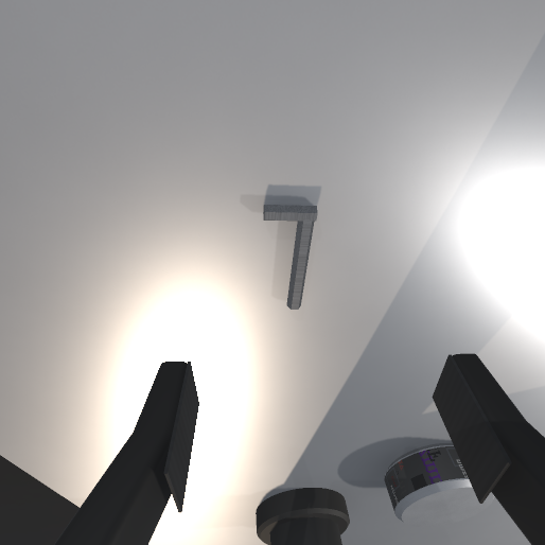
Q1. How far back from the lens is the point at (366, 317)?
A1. 21.1 centimeters

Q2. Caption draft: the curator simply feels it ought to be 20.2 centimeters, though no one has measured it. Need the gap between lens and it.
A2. 21.1 centimeters

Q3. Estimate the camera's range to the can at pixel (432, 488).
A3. 28.5 centimeters

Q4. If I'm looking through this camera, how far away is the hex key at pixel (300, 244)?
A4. 16.8 centimeters

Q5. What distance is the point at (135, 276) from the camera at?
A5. 17.9 centimeters

